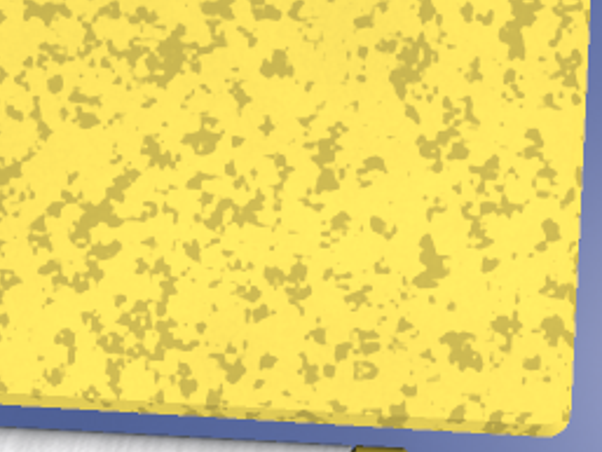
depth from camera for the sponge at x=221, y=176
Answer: 12.7 centimeters
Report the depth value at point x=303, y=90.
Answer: 12.7 centimeters
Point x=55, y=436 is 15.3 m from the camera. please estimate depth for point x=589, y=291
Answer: 15.2 centimeters
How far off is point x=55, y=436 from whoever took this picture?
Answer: Roughly 15.3 centimeters. The 15.3 m figure must have the wrong number or unit.
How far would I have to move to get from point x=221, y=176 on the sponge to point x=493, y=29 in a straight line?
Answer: 4.4 centimeters
